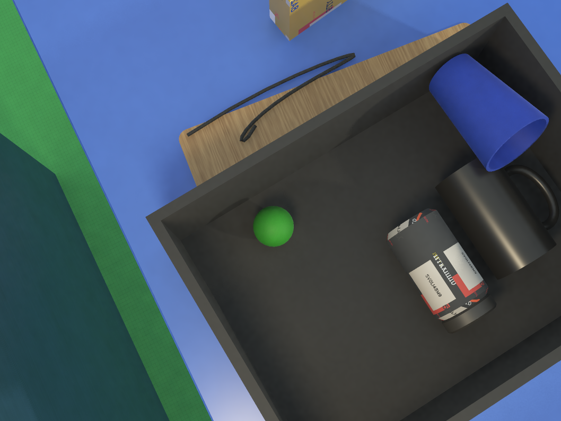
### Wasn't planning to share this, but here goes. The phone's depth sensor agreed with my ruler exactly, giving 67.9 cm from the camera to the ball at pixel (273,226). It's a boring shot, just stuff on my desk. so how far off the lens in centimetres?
67.9 cm

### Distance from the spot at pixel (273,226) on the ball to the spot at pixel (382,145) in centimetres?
16 cm

